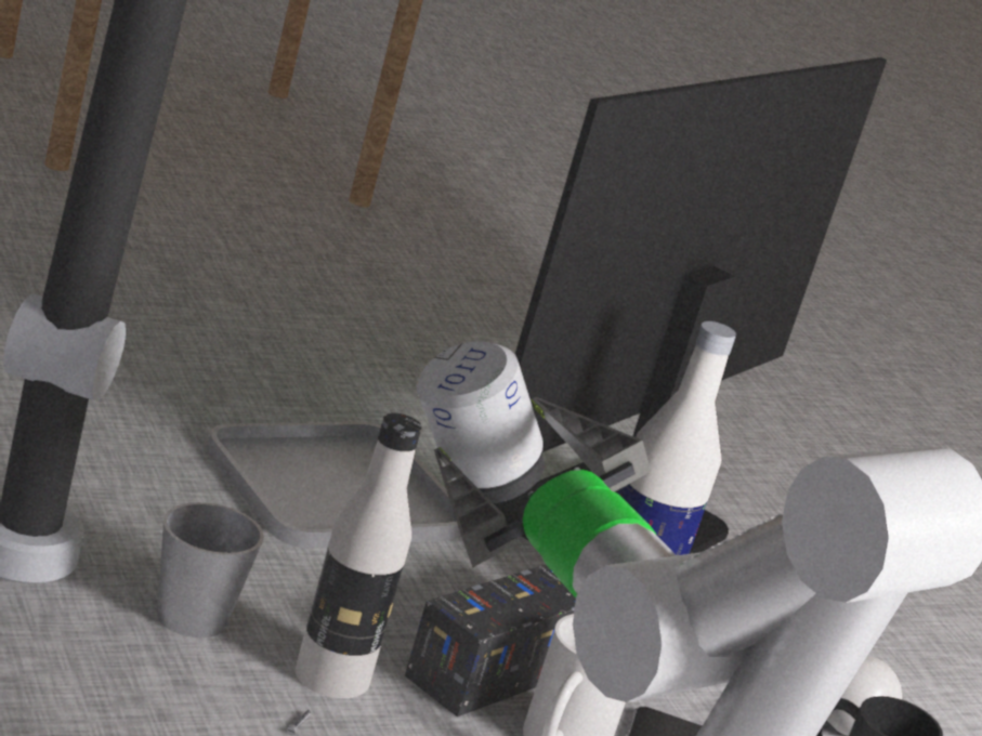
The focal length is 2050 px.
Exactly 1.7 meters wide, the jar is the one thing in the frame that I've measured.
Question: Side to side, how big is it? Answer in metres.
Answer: 1.7 meters can't be right. It looks like about 0.07 meters.

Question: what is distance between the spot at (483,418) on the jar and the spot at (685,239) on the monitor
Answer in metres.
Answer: 0.5 meters.

